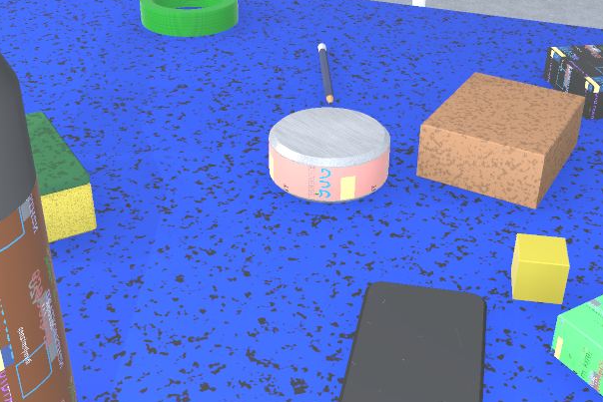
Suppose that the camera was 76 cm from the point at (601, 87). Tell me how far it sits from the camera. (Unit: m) 0.76 metres
